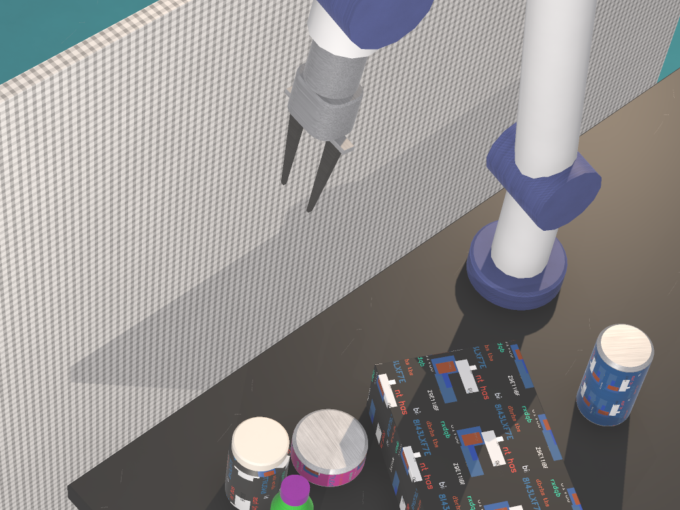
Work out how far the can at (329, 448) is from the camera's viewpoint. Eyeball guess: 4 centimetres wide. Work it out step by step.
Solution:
Actual size ≈ 8.4 cm
Endpoints: (291, 440), (366, 455)
Size in pixels = sqrt((366 - 291)^2 + (455 - 440)^2) = 76 px
Focal length ≈ 1800 px
Depth = focal length * actual size / size in pixels = 1800 * 8.4 / 76 = 198.9 cm
